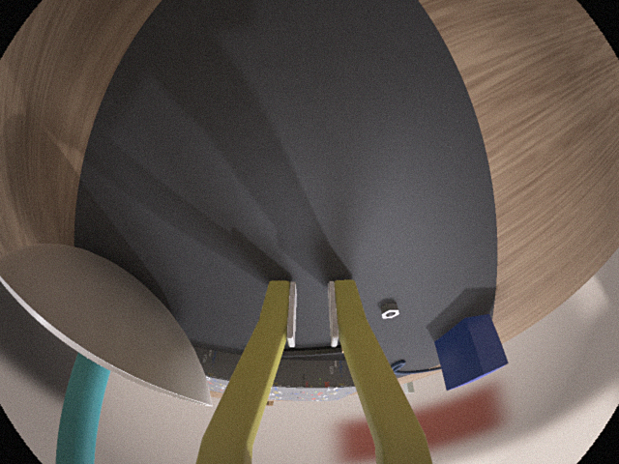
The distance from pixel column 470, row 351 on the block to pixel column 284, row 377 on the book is 160 mm.
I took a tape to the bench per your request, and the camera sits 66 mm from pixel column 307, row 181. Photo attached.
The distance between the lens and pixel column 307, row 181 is 66 mm.
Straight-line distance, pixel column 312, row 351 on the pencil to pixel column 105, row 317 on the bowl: 140 mm.
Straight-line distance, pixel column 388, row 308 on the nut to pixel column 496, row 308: 135 mm.
